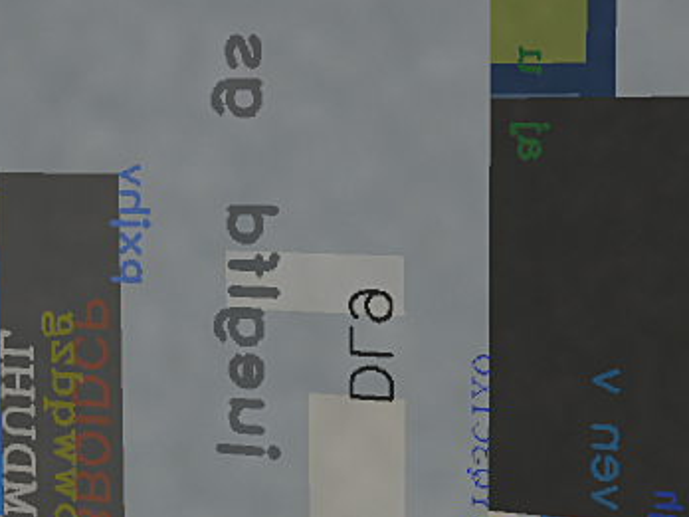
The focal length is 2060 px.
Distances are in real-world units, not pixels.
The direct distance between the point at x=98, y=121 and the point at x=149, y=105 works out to 0.01 m.
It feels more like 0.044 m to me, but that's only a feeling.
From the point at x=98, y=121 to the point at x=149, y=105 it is 0.01 m.
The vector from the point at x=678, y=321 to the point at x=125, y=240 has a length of 0.09 m.
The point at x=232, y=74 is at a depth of 0.314 m.
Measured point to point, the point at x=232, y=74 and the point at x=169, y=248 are 0.029 m apart.
